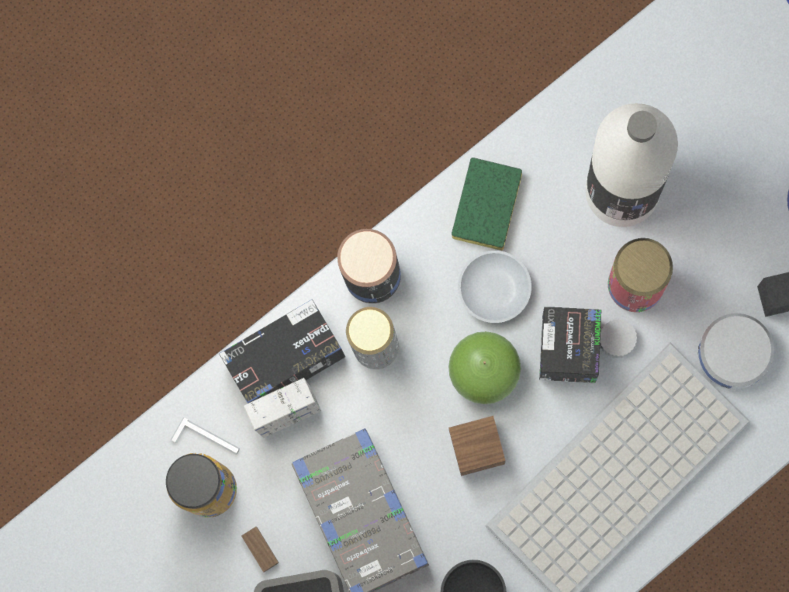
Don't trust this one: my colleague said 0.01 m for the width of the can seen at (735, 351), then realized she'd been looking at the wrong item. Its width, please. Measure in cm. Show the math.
Depth: about 230.3 cm
Opposite edges: (709, 325), (762, 377)
Size in pixels = sqrt((762 - 709)^2 + (377 - 325)^2) = 74 px
Focal length: about 2010 px
Real size = depth * size in pixels / focal length = 230.3 * 74 / 2010 = 8.5 cm
